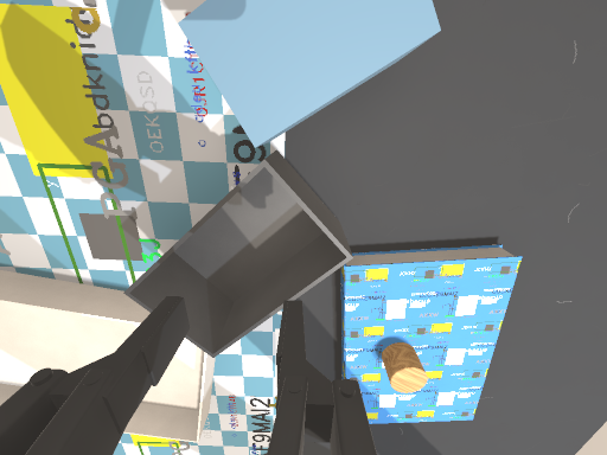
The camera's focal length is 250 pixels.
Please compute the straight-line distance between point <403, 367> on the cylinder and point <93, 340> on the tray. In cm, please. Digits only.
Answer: 28.5
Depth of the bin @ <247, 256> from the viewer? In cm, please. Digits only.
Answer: 20.1
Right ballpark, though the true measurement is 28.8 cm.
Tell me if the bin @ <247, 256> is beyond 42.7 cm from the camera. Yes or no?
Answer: No.
